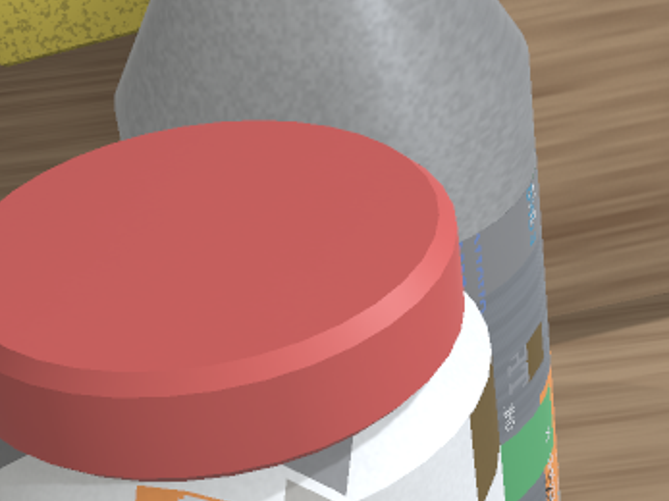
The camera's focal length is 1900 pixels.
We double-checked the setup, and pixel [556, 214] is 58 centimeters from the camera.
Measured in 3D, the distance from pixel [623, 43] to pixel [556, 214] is 5.7 centimeters.
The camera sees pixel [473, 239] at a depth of 37 centimeters.
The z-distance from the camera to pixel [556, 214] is 58 centimeters.
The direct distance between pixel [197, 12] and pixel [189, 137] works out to 5 centimeters.
